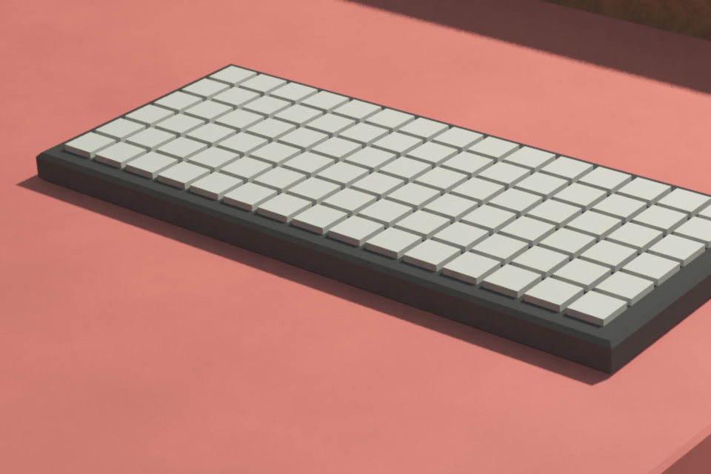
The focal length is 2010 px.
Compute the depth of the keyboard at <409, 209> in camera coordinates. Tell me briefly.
Around 820 mm.
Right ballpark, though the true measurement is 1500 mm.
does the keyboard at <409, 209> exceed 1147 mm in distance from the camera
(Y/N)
Y
